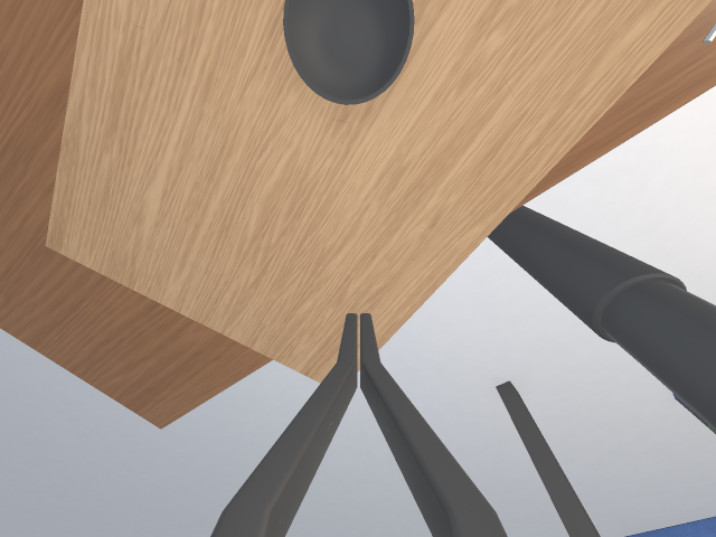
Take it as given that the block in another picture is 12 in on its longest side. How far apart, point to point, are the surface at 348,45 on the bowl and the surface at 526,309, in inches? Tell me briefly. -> Somewhere around 45.4 in.
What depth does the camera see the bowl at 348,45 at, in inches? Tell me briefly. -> 8.4 in from the camera.
